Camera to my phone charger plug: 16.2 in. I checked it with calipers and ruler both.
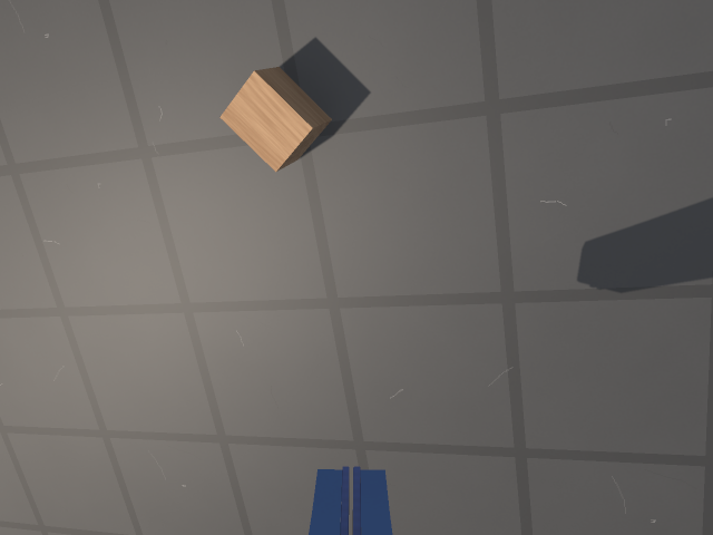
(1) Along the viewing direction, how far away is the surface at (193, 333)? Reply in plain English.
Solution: The surface at (193, 333) is at a depth of 9 in.
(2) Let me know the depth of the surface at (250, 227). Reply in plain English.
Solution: The distance between the lens and the surface at (250, 227) is 8.1 in.
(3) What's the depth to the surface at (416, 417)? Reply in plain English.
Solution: The depth at the surface at (416, 417) is 8.5 in.
